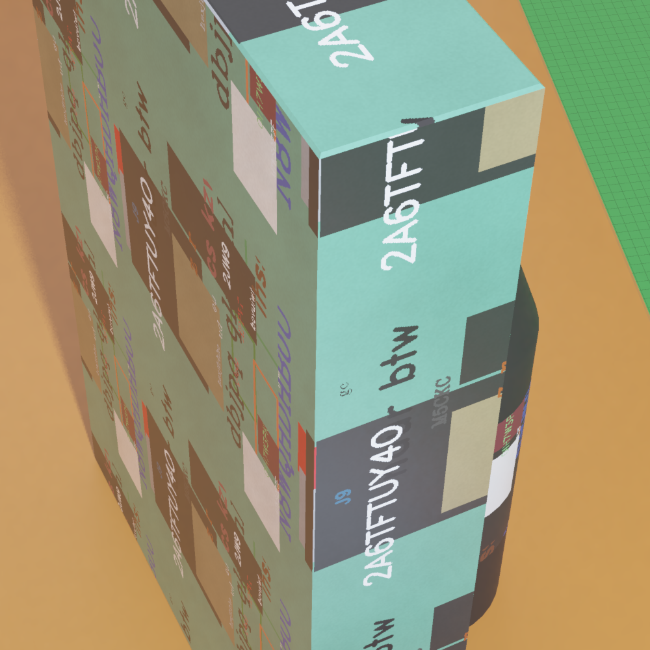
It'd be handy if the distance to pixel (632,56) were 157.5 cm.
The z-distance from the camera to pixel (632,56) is 217 cm.
